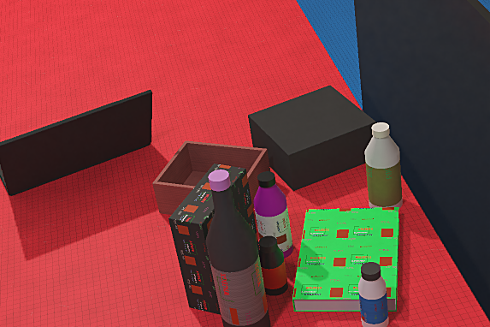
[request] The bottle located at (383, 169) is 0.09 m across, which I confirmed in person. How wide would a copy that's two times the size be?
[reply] Going by the figure you gave, it's 0.18 m.
